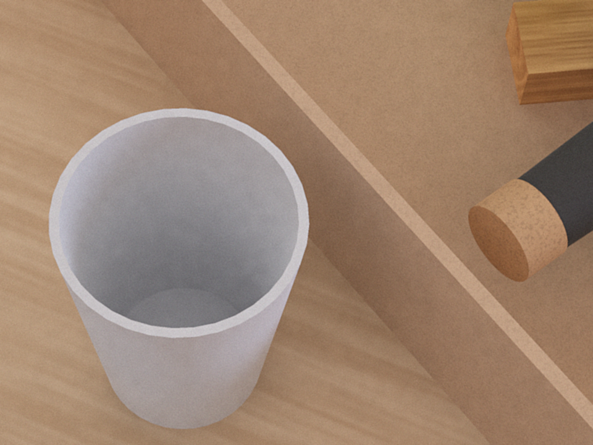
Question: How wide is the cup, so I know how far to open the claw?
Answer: 0.075 meters

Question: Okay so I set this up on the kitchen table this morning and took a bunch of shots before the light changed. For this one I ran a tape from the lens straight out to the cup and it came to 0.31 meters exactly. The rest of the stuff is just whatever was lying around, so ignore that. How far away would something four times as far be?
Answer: 1.24 meters

